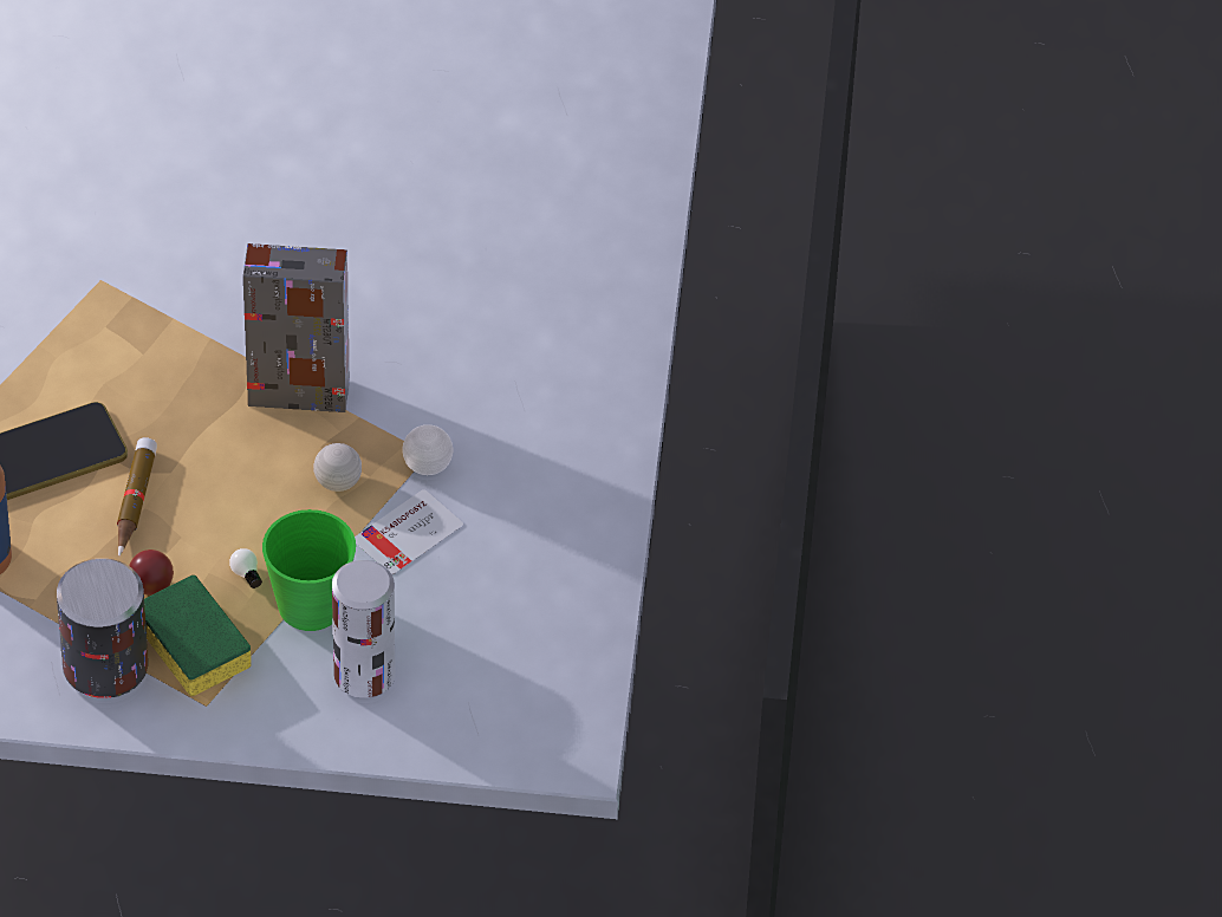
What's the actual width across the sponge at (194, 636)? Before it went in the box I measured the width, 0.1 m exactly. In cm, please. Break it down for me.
True size ≈ 10.0 cm (your figure)
No estimate is needed, so the answer is 10.0 cm.
